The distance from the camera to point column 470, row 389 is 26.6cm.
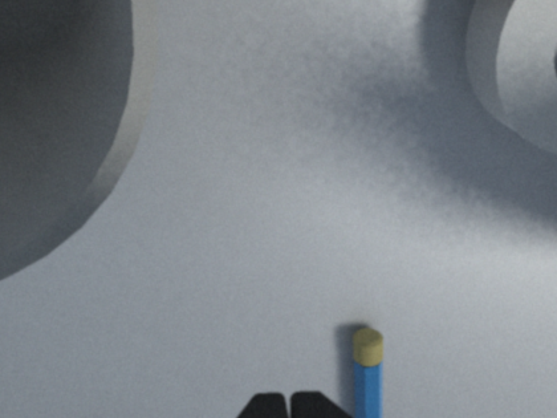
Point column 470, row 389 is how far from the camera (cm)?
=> 26.6cm
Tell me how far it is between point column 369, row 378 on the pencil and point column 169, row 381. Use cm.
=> 7.2cm
